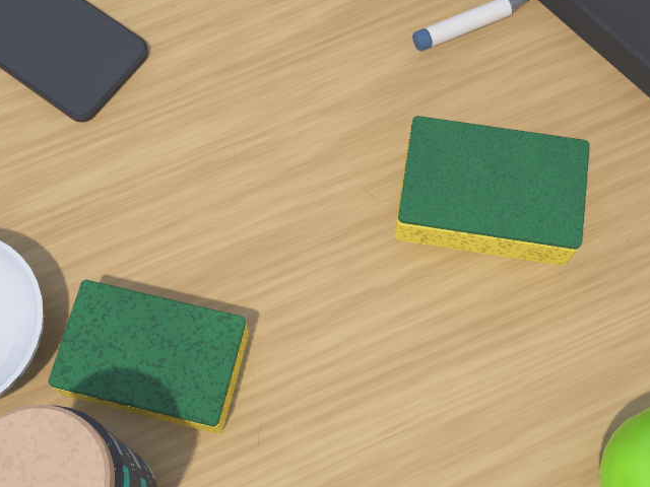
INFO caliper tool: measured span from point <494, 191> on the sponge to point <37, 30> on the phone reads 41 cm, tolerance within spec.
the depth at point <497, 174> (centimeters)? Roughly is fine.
76 cm.
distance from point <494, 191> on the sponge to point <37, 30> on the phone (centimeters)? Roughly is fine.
41 cm.
